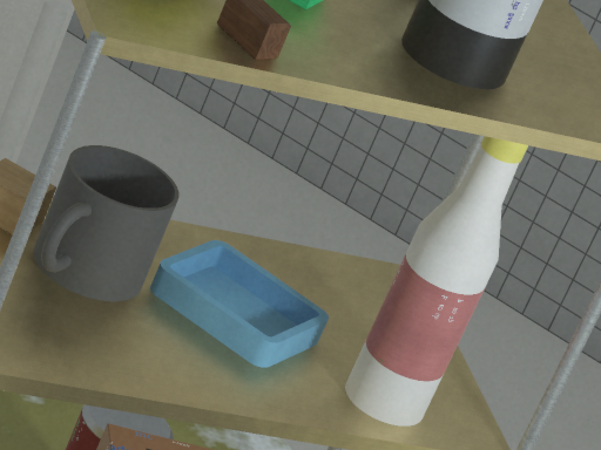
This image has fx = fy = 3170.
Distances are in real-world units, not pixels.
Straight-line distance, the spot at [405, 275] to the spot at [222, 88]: 2.92 metres.
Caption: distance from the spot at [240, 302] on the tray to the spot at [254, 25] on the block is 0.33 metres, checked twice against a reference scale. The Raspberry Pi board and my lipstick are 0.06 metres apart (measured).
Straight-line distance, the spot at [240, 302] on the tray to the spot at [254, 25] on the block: 0.33 metres.
